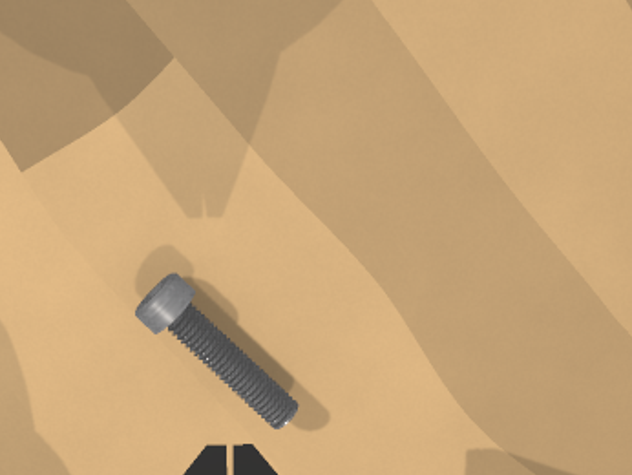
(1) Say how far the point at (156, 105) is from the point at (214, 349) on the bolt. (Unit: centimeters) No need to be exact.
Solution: Just about 5 centimeters.
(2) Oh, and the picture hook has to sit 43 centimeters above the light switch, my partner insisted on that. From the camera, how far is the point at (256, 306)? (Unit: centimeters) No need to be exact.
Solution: Maybe 16 centimeters.
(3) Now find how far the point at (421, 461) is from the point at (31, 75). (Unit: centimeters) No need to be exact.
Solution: About 12 centimeters.
